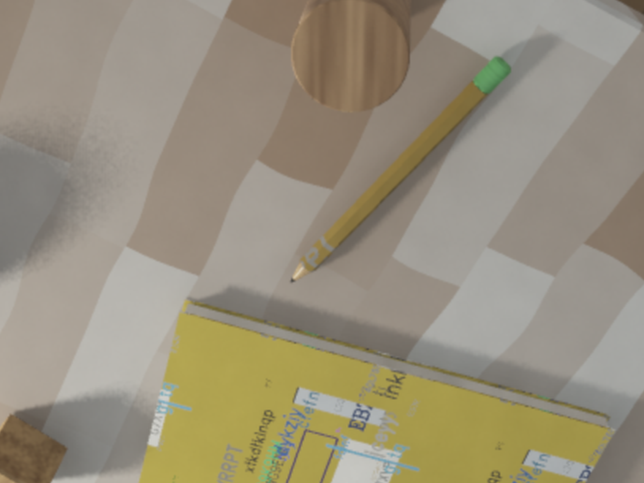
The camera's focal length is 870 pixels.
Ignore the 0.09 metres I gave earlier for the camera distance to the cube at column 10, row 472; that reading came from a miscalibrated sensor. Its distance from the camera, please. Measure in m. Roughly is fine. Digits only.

0.42

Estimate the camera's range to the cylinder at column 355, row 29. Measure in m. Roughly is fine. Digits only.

0.25

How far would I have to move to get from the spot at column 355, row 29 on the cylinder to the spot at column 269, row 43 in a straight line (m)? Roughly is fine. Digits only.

0.09

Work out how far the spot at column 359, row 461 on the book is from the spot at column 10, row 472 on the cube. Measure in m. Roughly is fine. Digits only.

0.16

